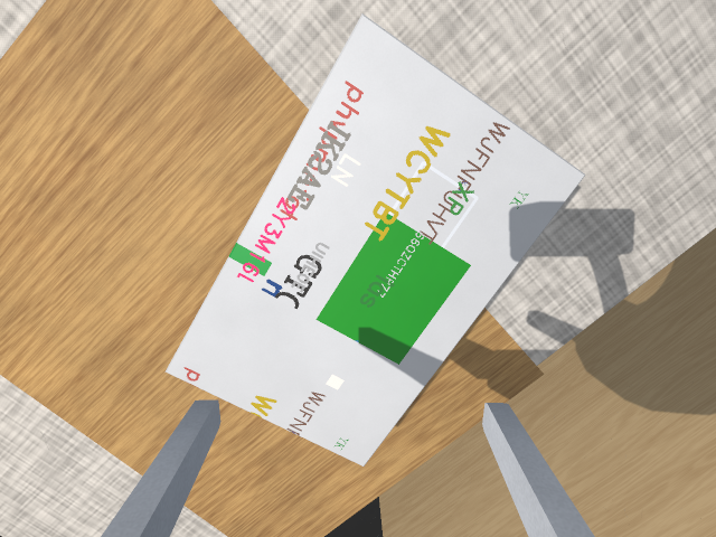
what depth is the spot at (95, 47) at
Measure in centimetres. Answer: 24.2 centimeters
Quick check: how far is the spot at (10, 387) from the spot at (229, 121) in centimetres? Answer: 26.2 centimeters
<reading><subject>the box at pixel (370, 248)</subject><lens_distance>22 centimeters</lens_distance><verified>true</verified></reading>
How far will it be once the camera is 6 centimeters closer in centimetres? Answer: 16 centimeters
